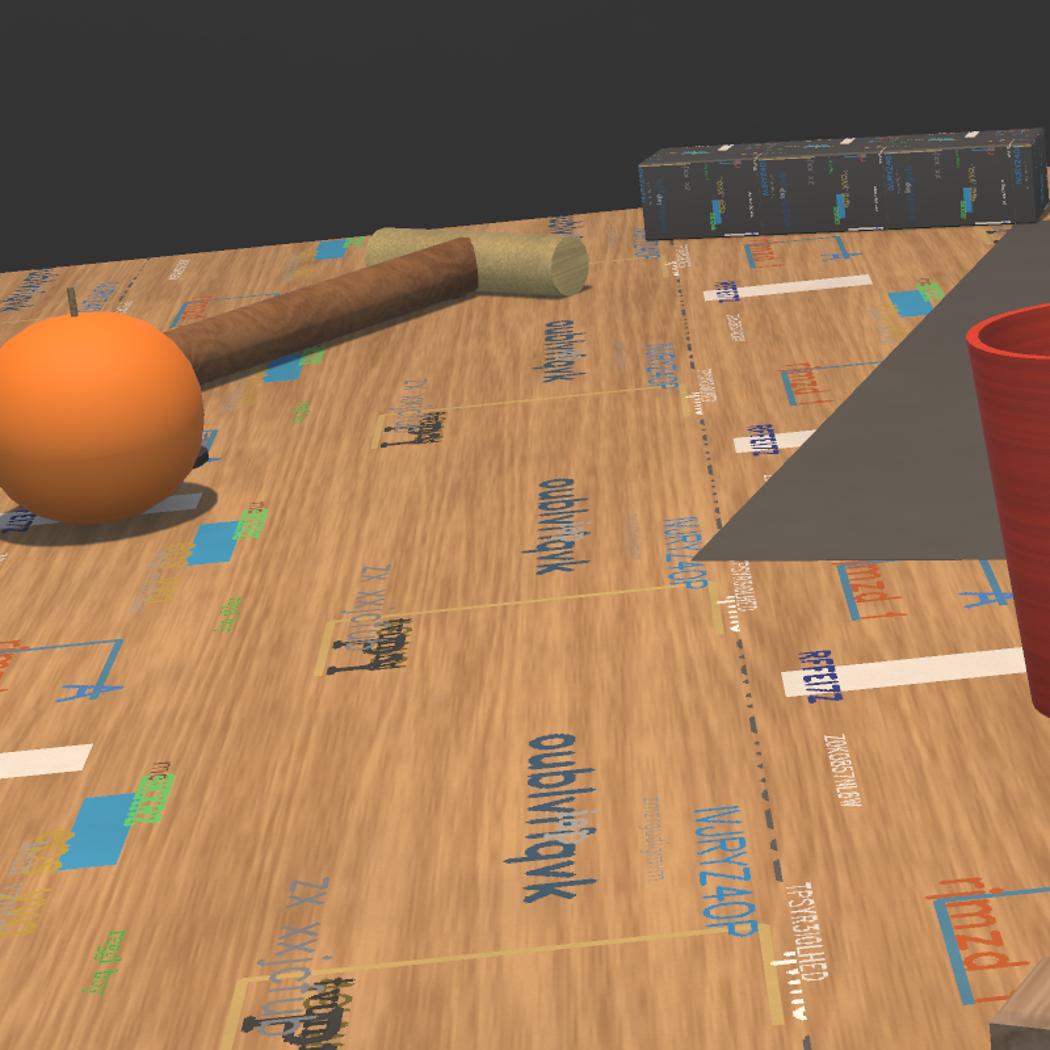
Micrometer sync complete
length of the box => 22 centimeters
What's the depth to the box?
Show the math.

Physical span = 22.0 cm (as stated)
Edges: (642, 196), (1046, 175)
Apparent span = √((1046 − 642)² + (196 − 175)²) = 405 px
Focal length ≈ 3100 px
Depth = focal length × physical span ÷ apparent span = 3100 × 22.0 ÷ 405 = 168.4 cm
